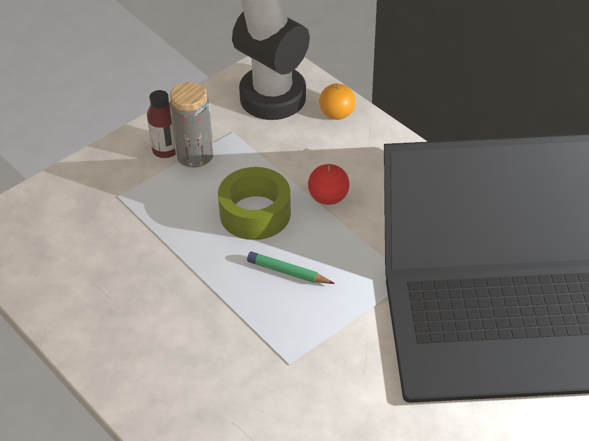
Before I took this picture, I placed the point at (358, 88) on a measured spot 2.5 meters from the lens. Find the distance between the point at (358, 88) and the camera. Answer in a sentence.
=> It's 2.5 meters, as stated.
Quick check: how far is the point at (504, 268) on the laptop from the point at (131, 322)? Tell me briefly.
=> 0.47 meters
